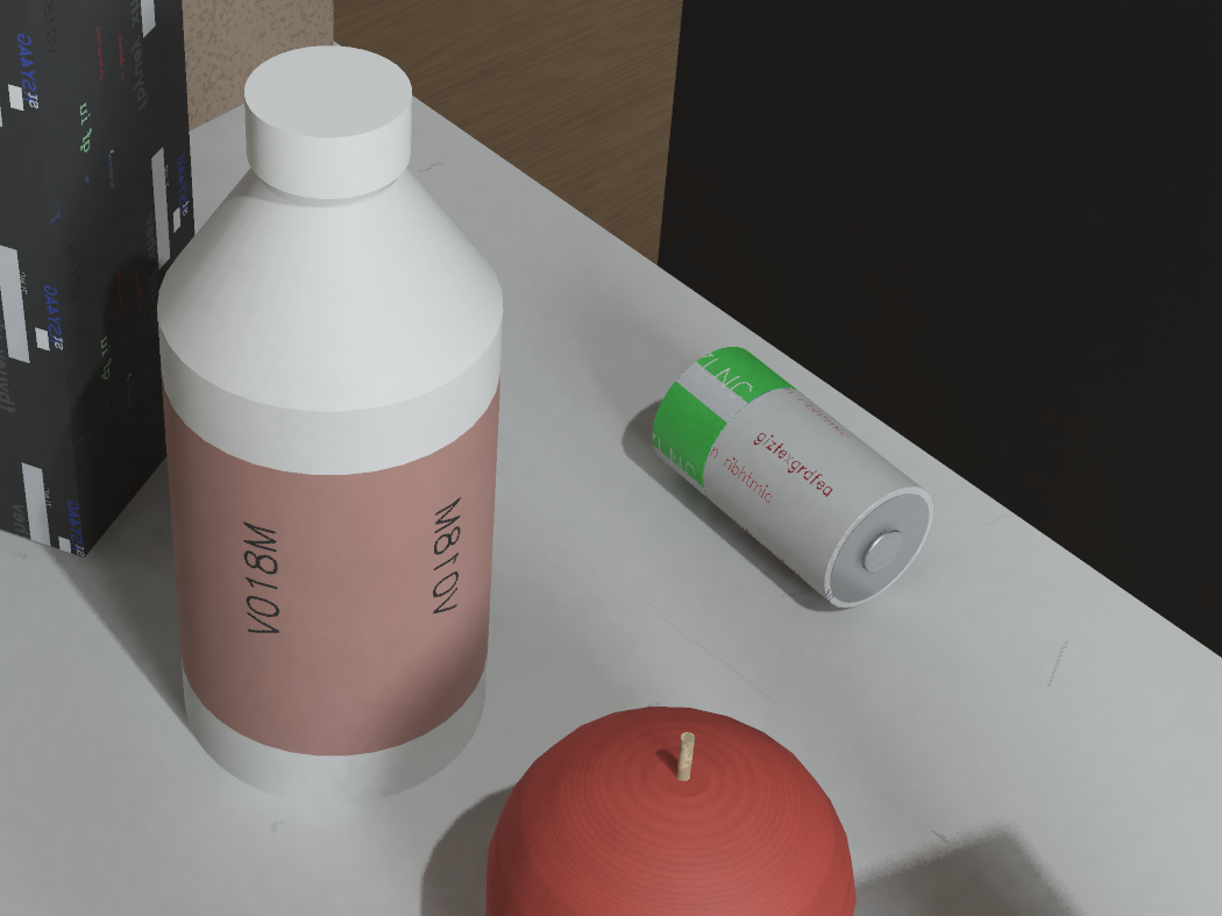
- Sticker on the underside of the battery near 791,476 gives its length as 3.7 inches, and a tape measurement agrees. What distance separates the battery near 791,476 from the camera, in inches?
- 30.4 inches from the camera.
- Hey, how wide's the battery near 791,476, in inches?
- 1.7 inches
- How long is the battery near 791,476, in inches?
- 3.7 inches.
